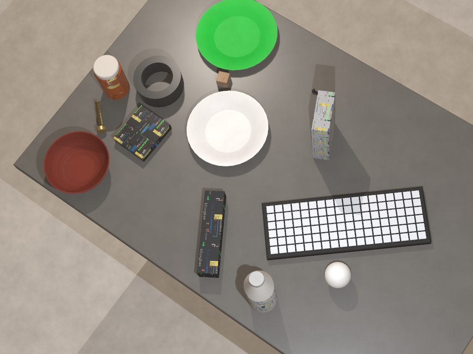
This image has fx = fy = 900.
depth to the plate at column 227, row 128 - 209 cm
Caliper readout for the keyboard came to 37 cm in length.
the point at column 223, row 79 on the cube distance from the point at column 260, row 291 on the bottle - 58 cm
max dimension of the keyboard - 37 cm
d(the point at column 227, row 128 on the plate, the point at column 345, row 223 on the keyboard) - 37 cm
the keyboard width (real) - 14 cm
